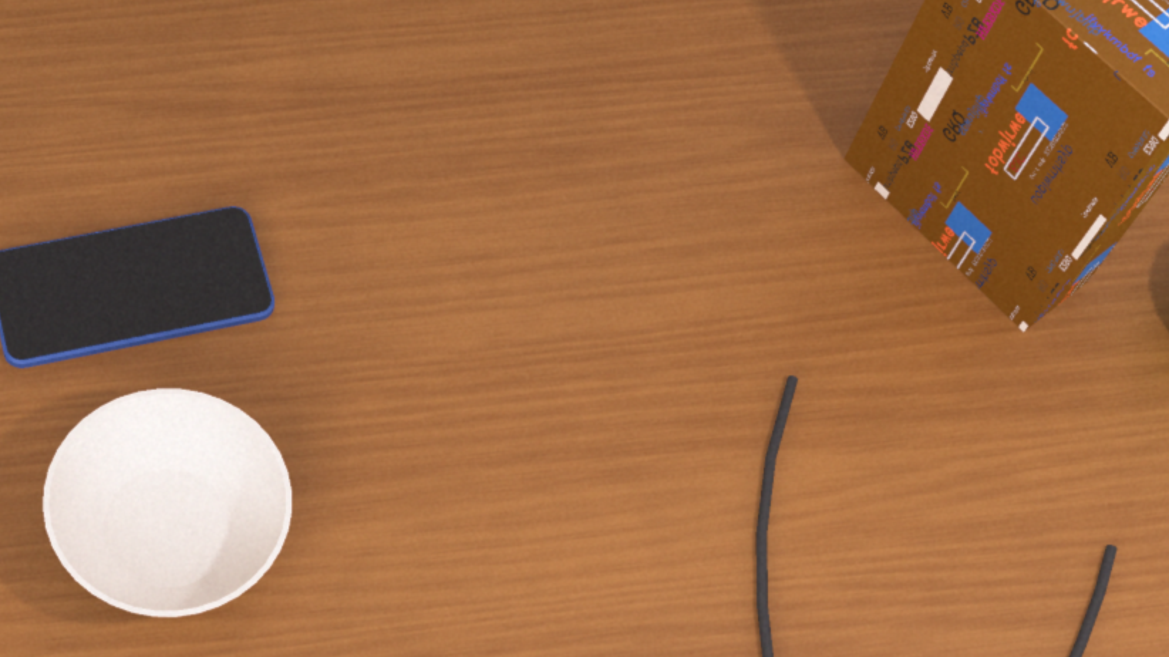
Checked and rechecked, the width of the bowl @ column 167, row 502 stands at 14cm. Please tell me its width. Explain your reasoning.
True size = 14.0 cm, as given
There's nothing to calculate: the width is 14.0 cm.
